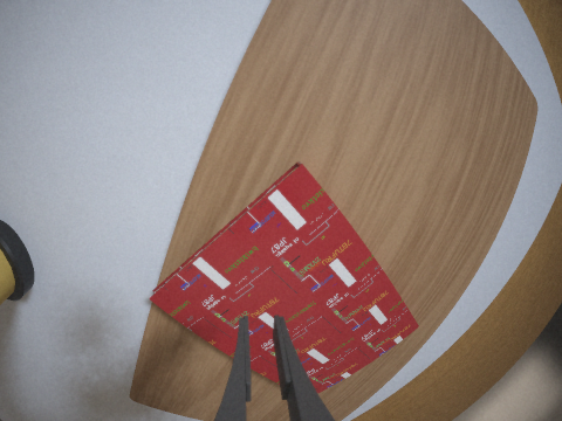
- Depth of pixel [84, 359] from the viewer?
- I'd estimate 21 cm.
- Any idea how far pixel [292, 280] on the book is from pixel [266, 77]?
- My estimate is 14.5 cm.
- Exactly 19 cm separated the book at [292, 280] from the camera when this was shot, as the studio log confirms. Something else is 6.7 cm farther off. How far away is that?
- Going by the figure you gave, it's 25.7 cm.
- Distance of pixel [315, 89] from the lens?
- The depth is 16 cm.
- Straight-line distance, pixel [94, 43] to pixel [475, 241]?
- I get 40.3 cm.
